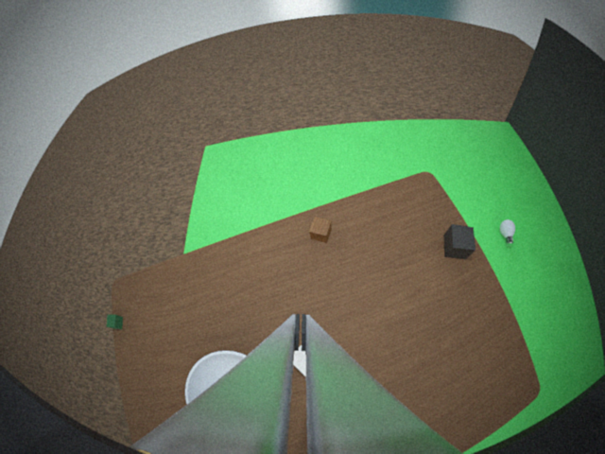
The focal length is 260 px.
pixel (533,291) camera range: 27 cm
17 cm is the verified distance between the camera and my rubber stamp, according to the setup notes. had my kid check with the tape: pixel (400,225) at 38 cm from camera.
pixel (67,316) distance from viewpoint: 134 cm
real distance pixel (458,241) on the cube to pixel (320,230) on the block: 20 cm
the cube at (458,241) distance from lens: 31 cm
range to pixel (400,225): 38 cm
